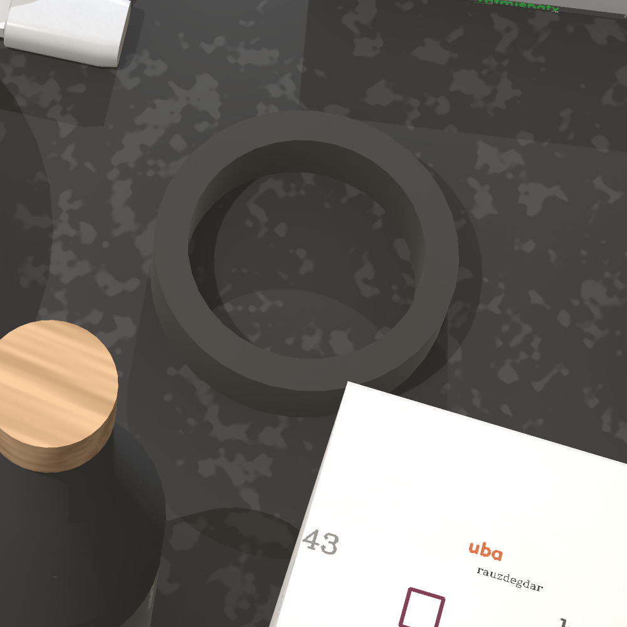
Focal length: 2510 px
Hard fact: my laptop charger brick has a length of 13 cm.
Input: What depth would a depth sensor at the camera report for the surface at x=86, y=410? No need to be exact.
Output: Approx. 55 cm
